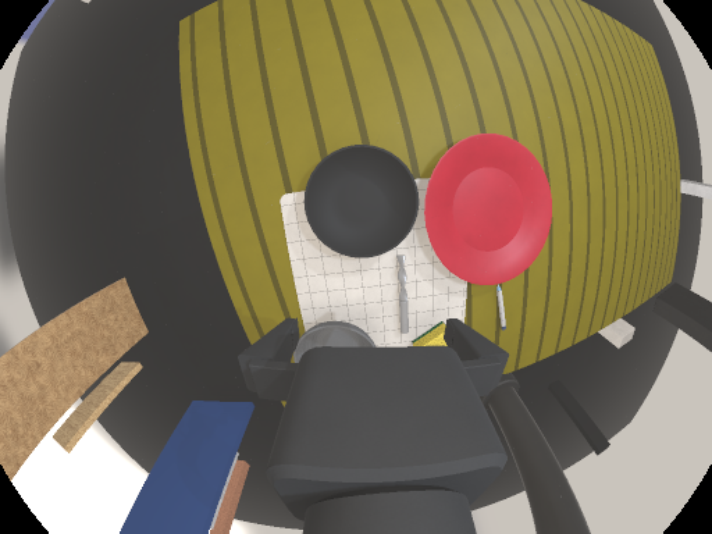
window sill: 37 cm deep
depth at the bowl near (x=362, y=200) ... 31.3 cm
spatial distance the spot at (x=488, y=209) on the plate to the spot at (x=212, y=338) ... 142.7 cm
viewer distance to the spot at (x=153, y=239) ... 104.3 cm
